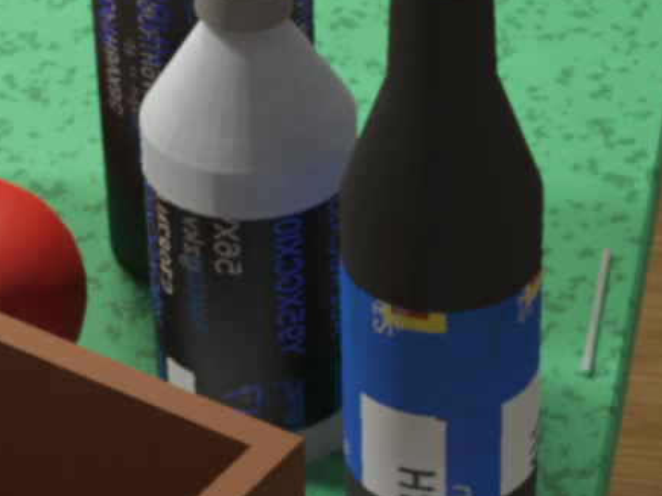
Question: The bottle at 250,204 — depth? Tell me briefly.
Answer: Maybe 0.967m.

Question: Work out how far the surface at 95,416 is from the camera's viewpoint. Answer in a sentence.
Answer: I'd estimate 0.884m.

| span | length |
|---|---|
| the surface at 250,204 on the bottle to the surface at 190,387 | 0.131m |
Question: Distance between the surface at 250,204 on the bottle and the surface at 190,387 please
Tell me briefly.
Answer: Straight line: 0.131m.

